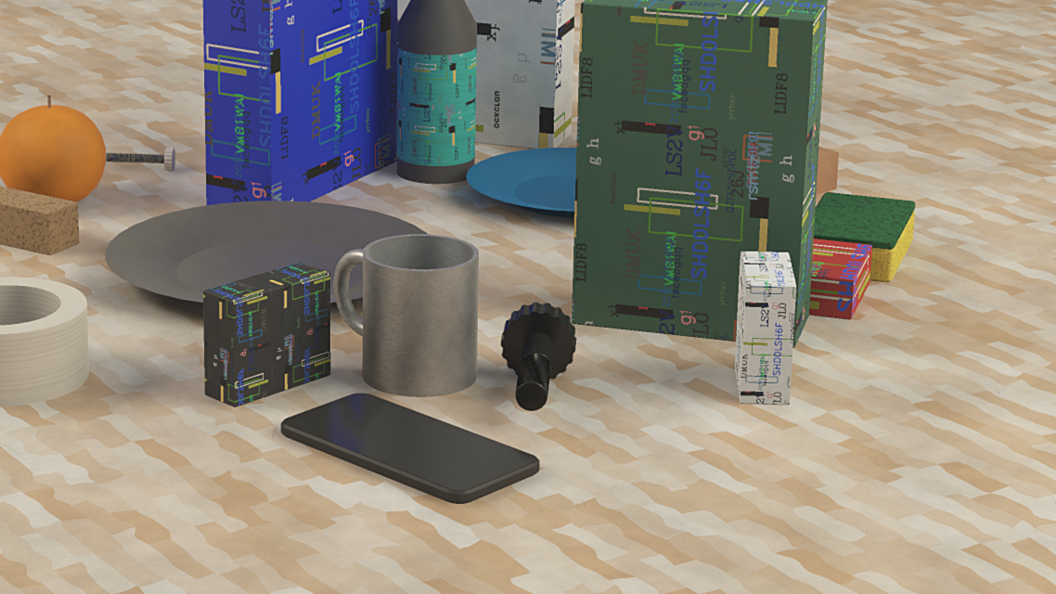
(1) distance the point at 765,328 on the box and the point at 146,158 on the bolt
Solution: Close to 0.66 meters.
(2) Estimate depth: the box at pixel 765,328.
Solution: 1.61 meters or so.
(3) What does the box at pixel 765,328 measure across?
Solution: I'd say 0.03 meters.
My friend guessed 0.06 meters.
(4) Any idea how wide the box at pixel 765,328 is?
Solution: Probably around 0.03 meters.
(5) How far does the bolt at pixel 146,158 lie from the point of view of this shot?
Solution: About 2.09 meters from the camera.
